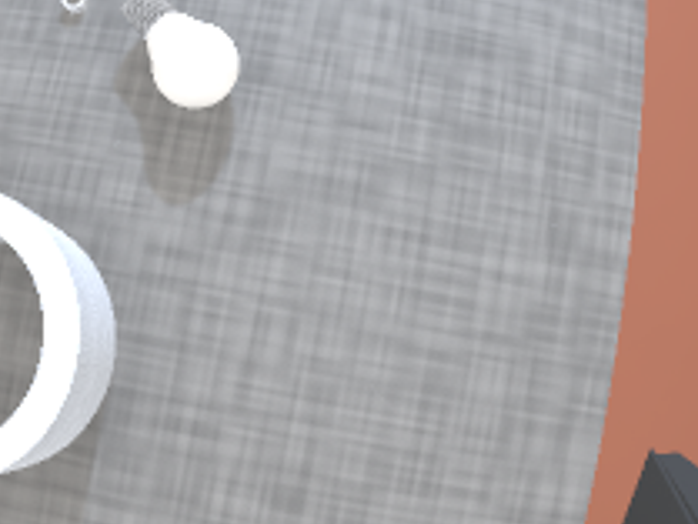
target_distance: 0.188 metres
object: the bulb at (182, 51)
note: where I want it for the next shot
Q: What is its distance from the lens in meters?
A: 0.265 metres
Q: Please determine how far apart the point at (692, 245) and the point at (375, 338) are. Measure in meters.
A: 0.134 metres
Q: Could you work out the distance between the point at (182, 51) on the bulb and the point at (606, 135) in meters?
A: 0.166 metres
